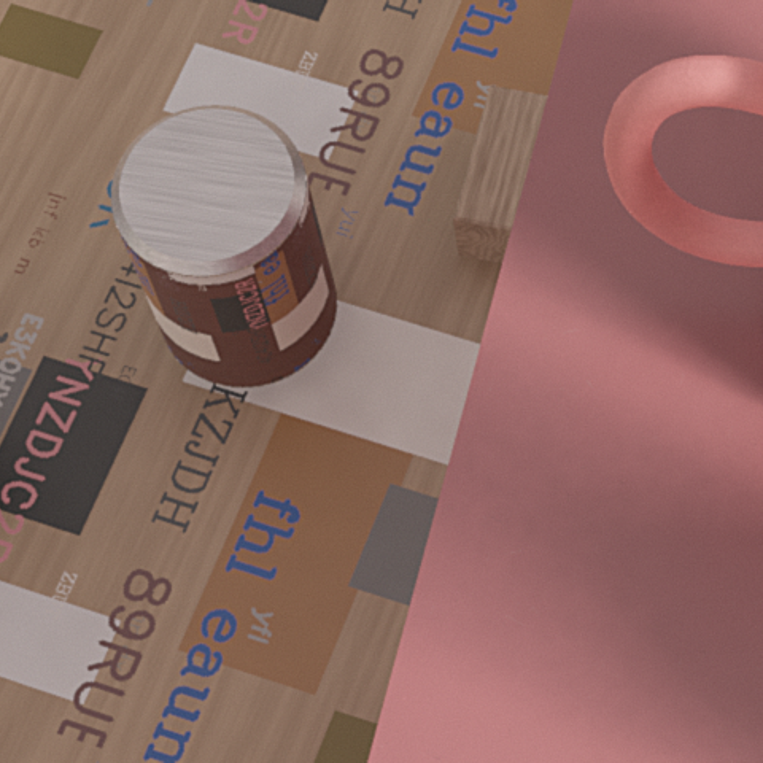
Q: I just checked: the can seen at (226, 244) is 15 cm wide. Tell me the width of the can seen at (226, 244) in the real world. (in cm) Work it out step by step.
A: True size = 15.0 cm, as given
Answer: 15.0 cm
